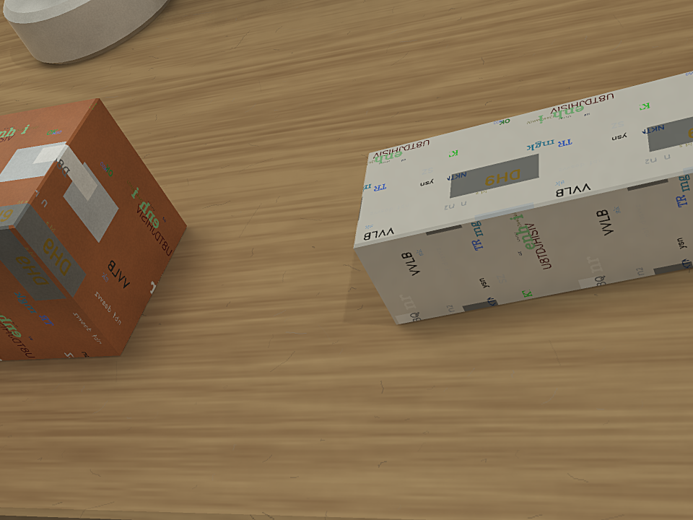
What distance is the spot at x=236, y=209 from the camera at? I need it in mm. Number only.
454

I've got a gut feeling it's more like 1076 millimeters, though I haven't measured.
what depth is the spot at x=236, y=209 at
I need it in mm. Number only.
454

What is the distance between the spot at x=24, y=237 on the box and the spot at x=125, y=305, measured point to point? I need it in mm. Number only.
56

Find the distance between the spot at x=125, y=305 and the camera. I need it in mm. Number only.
420

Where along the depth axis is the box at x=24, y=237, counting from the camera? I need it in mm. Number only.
377

